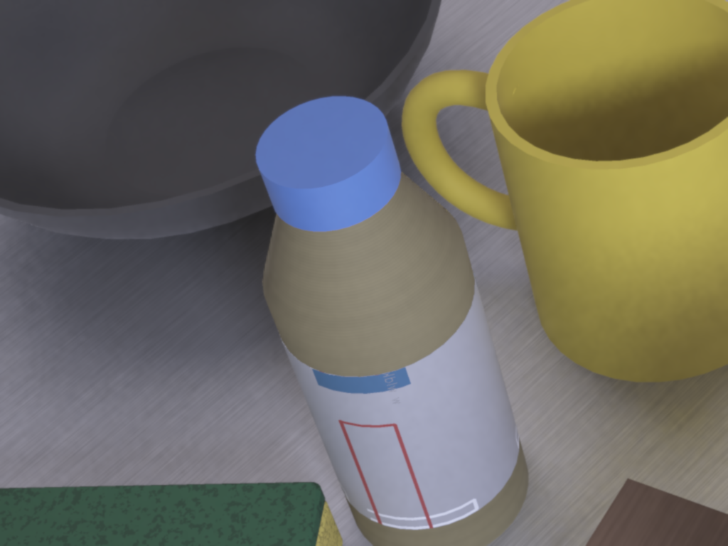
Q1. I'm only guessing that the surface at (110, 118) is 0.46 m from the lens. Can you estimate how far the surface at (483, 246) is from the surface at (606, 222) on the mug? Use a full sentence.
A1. Going straight from the surface at (606, 222) on the mug to the surface at (483, 246) covers 0.1 m.

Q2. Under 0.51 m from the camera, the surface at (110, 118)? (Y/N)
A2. N.

